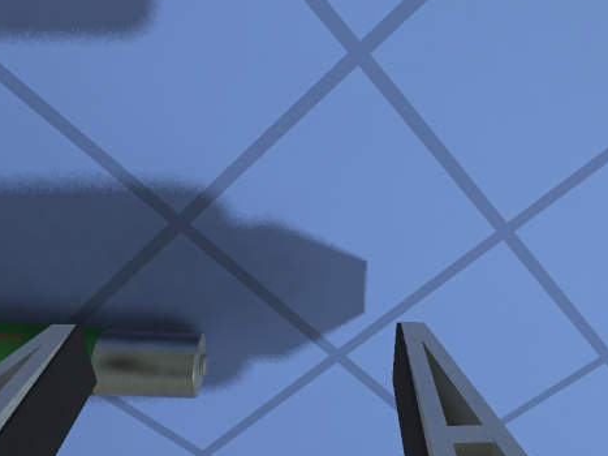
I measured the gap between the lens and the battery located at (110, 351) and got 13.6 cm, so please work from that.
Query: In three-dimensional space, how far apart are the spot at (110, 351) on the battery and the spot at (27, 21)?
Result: about 8 cm
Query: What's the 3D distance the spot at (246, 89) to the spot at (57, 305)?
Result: about 8.2 cm
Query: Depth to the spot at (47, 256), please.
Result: about 14 cm
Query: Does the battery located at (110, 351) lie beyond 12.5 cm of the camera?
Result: yes
